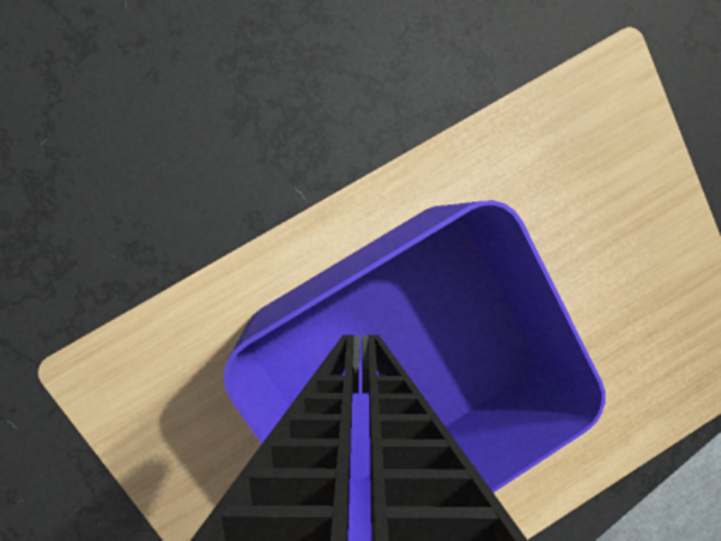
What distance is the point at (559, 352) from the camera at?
235 mm
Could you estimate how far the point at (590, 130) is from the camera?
268 mm
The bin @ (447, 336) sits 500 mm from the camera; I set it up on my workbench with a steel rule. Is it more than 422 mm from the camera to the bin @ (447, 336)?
yes
